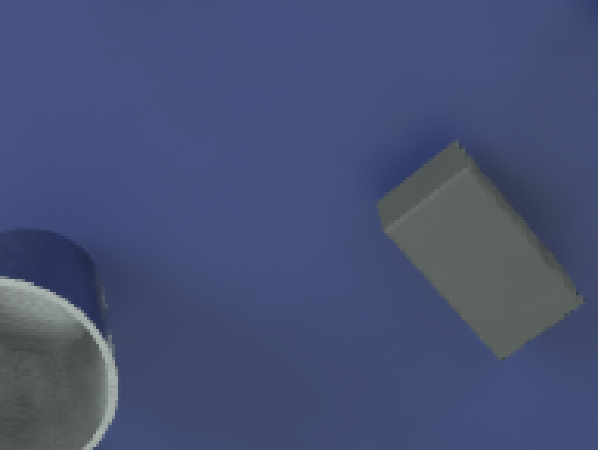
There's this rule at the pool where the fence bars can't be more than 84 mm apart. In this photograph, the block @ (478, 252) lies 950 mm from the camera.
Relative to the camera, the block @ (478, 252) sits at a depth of 950 mm.
